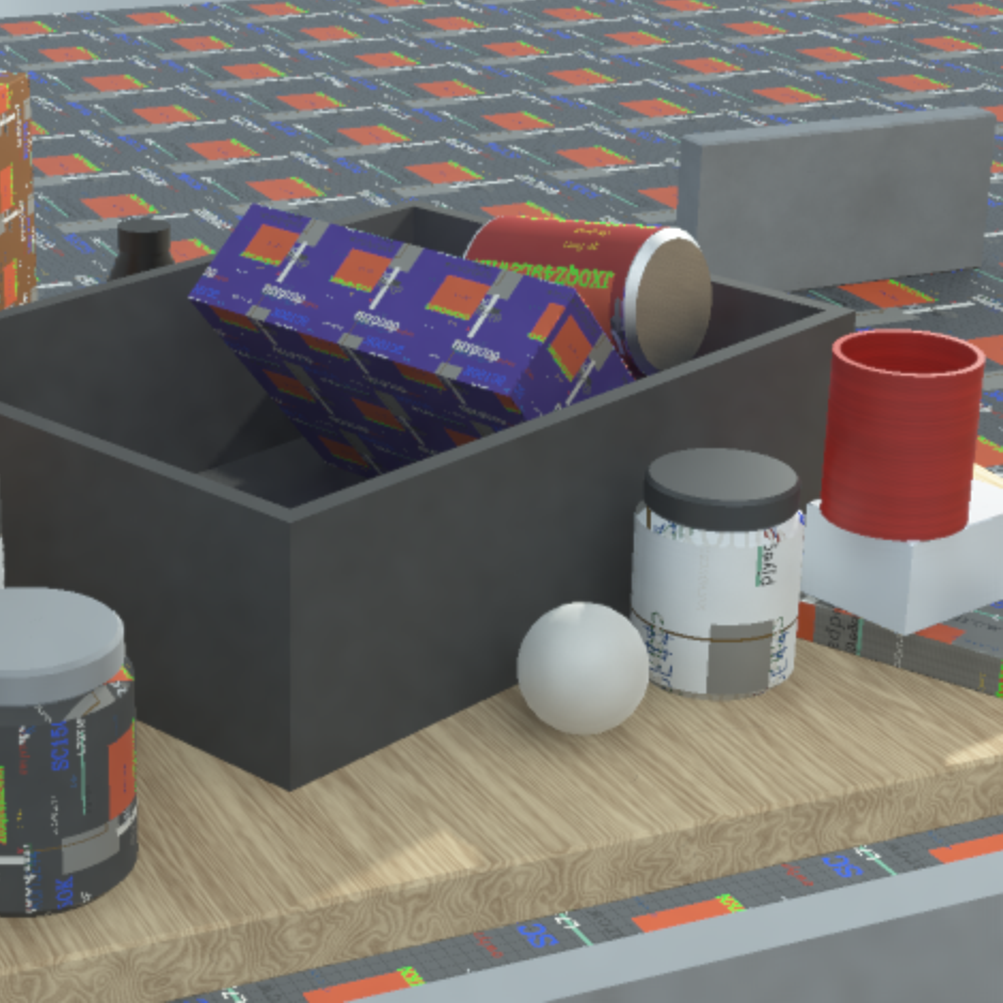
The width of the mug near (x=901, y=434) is 6.5 cm.
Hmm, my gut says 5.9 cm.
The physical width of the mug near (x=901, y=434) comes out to 6.5 cm.
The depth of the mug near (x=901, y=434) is 113.2 cm.
